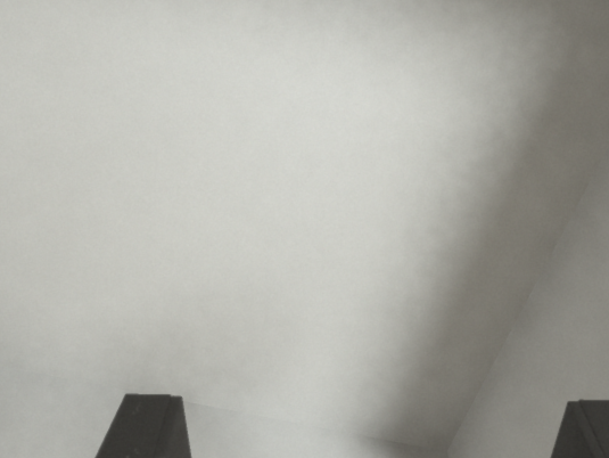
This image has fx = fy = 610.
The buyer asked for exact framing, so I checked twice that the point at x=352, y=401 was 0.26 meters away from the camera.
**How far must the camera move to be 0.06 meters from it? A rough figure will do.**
That would be 0.2 meters.

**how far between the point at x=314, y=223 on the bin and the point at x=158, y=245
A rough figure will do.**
0.06 meters

